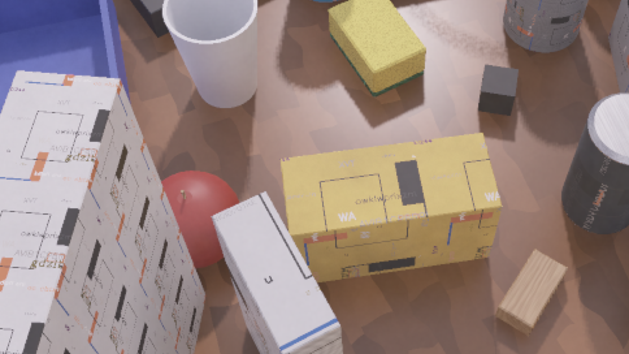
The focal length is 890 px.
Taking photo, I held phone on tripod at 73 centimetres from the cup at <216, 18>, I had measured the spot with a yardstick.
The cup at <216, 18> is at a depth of 73 centimetres.
